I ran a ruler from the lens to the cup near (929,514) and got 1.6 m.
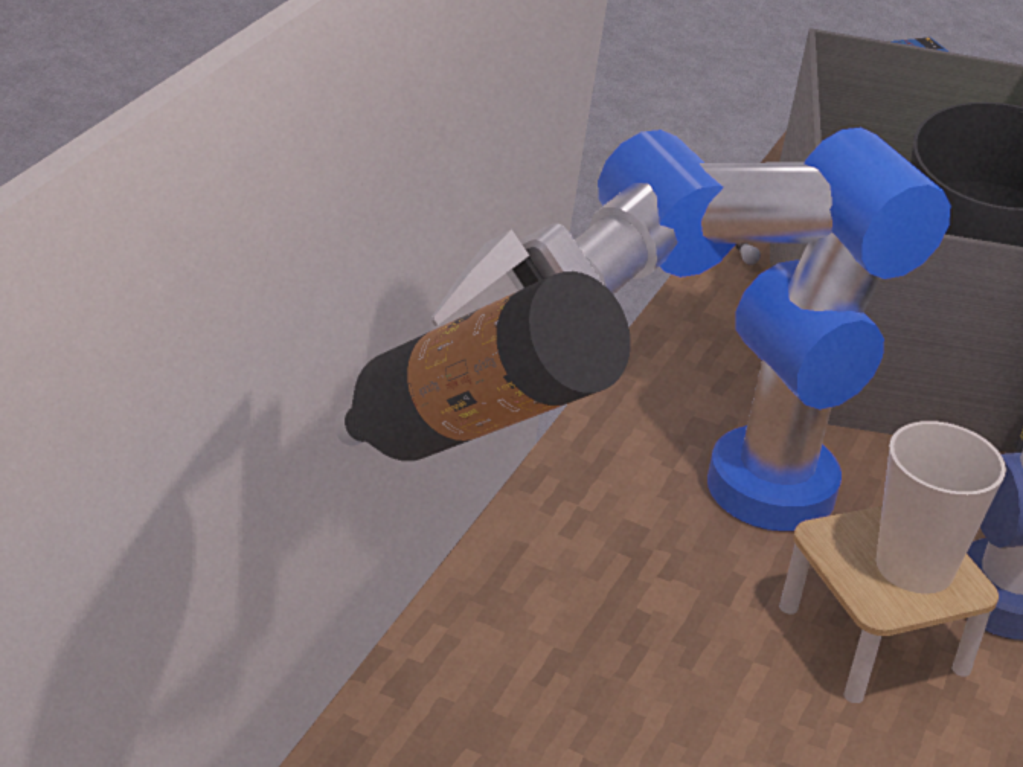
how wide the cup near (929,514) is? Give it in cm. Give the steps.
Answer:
Distance from the camera ≈ 160.0 cm (as stated)
Endpoints: (882, 502), (984, 514)
Apparent size = sqrt((984 - 882)^2 + (514 - 502)^2) = 103 px
Focal length ≈ 2040 px
True size = distance from the camera * apparent size / focal length = 160.0 * 103 / 2040 = 8.1 cm
